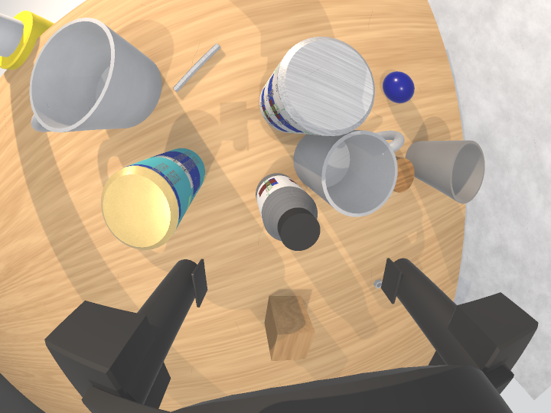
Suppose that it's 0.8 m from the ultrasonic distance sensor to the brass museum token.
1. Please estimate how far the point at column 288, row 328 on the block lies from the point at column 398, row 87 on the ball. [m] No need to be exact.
around 0.31 m
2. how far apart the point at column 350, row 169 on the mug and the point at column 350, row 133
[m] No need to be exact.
around 0.1 m
